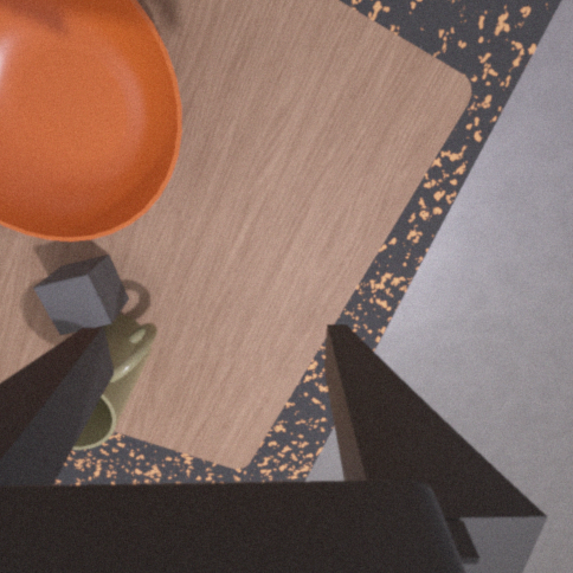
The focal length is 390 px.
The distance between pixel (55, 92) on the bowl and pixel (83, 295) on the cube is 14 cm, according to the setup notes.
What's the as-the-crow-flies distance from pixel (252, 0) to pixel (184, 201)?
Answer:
14.1 cm
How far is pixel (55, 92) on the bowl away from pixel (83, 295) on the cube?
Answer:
Straight line: 14 cm.
